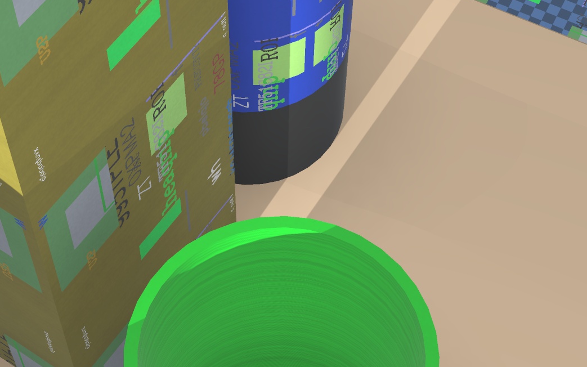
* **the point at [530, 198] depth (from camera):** 43 cm.
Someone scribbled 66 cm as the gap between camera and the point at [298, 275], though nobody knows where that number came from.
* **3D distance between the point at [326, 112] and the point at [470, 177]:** 5 cm.
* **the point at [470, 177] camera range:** 43 cm.
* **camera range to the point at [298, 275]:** 34 cm.
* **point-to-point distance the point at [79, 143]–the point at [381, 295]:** 8 cm.
